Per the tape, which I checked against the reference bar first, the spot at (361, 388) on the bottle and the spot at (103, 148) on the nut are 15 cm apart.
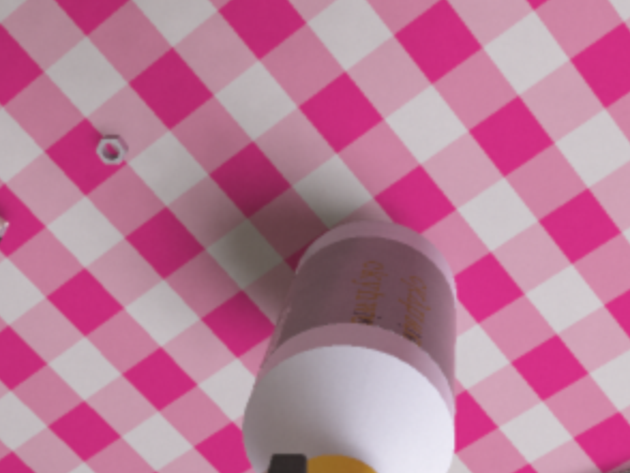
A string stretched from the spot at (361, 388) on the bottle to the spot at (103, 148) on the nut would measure 15 cm.
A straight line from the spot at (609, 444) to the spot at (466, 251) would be 11 cm long.
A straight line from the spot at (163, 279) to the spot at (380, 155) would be 10 cm long.
